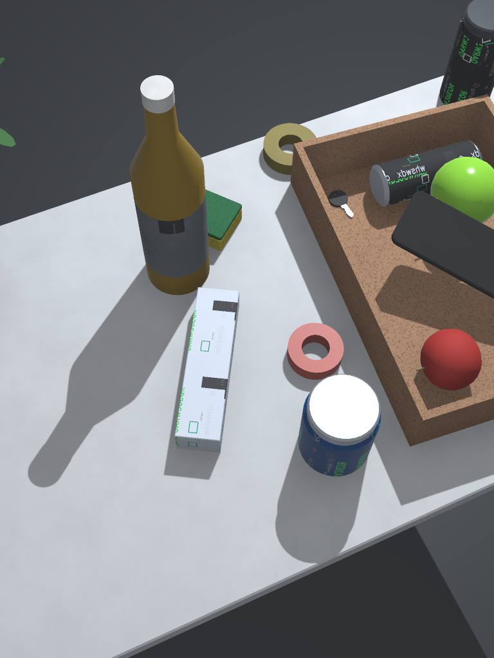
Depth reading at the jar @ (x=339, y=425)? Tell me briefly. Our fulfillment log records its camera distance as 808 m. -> Roughly 808 millimetres. The 808 m figure must have the wrong number or unit.
